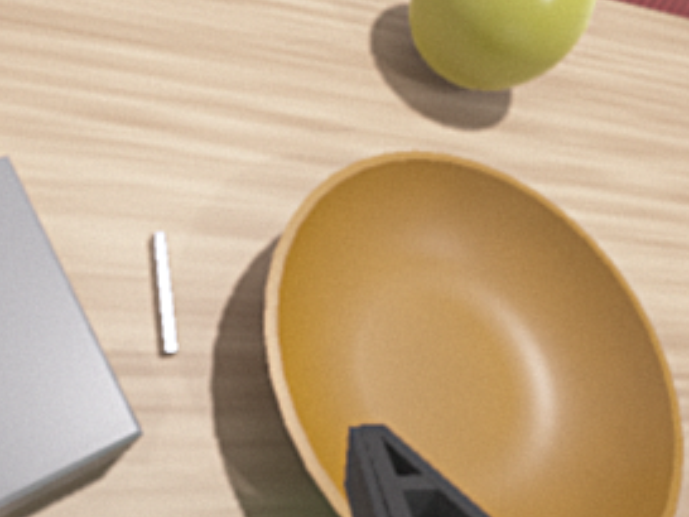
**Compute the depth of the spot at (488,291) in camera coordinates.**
23.1 centimeters

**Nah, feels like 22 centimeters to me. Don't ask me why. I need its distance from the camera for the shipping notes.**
23.1 centimeters

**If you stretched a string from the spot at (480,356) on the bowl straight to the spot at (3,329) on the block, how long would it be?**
14.6 centimeters

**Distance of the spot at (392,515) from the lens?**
10.3 centimeters

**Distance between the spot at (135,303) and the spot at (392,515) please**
10.2 centimeters

